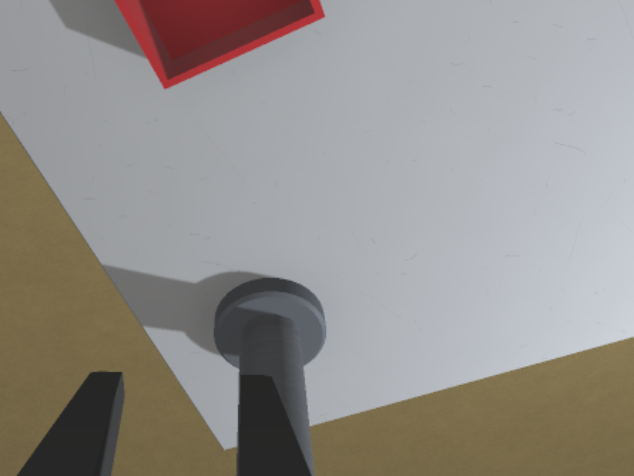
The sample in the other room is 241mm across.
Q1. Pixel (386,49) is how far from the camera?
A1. around 439mm

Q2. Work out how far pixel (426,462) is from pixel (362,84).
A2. around 1382mm

